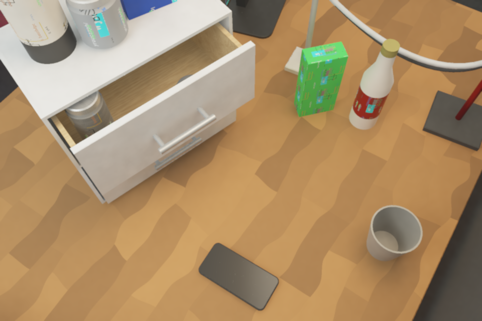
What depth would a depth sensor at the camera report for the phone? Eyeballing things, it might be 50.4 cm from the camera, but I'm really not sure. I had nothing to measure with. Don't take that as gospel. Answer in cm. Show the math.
Real span ≈ 6.8 cm
Edges: (229, 292), (249, 260)
Span in the image = sqrt((249 - 229)^2 + (292 - 260)^2) = 38 px
Focal length ≈ 450 px
Distance from the camera = focal length * real span / span in the image = 450 * 6.8 / 38 = 80.5 cm
